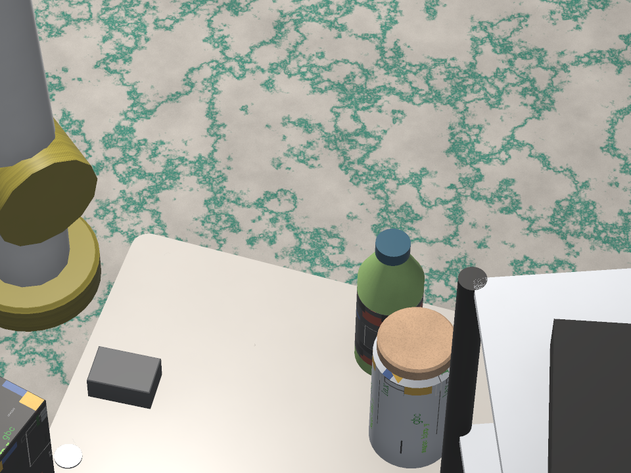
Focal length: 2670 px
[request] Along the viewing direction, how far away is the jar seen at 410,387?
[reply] About 2.2 meters.
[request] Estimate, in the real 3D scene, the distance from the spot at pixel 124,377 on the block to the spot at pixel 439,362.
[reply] Looks like 0.3 meters.
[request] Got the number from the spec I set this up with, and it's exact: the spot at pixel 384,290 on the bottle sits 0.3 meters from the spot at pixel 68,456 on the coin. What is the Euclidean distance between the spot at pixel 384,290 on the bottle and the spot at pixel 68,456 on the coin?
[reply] Straight line: 0.3 meters.
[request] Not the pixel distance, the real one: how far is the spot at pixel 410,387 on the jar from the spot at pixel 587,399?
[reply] I get 0.4 meters.
